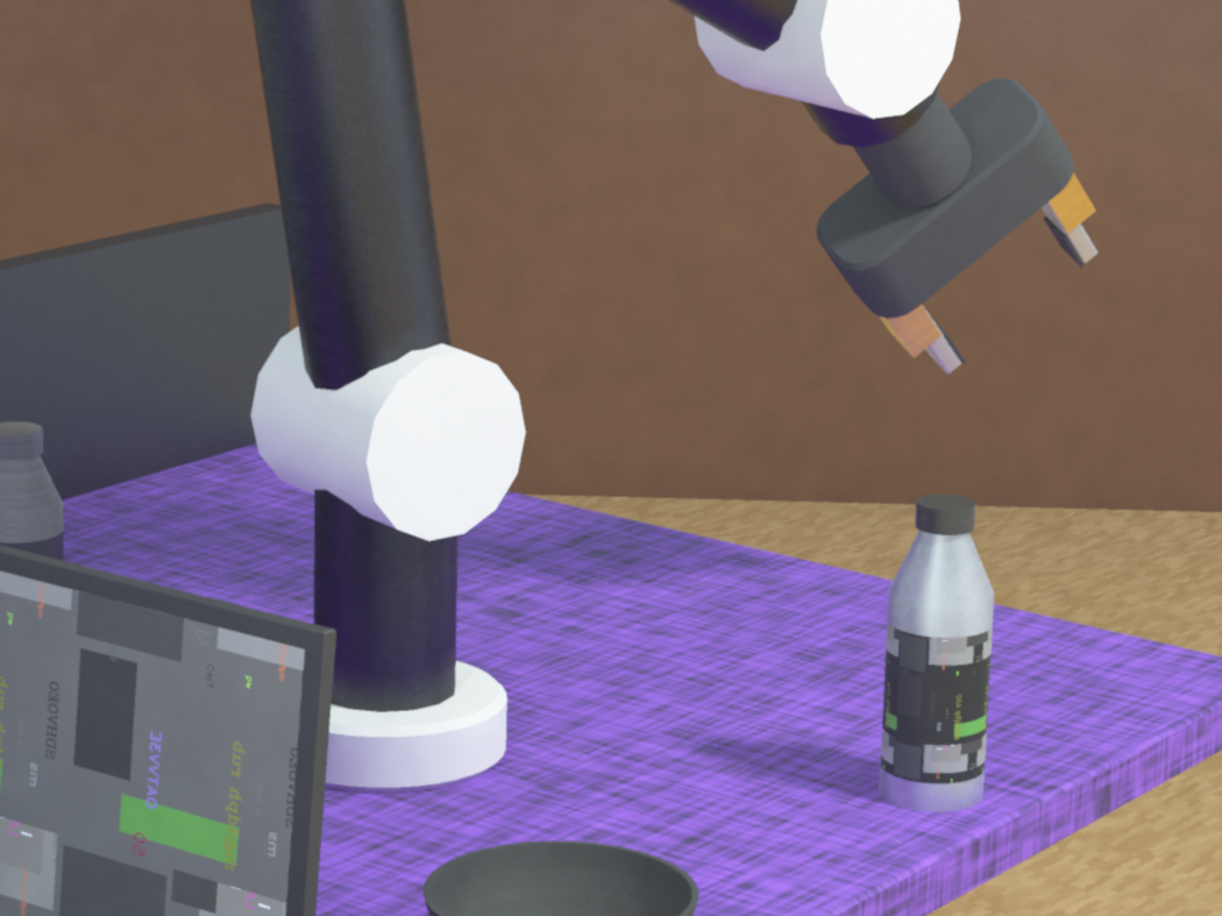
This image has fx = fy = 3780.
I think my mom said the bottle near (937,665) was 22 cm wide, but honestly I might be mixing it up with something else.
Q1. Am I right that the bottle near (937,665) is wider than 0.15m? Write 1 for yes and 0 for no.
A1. 0

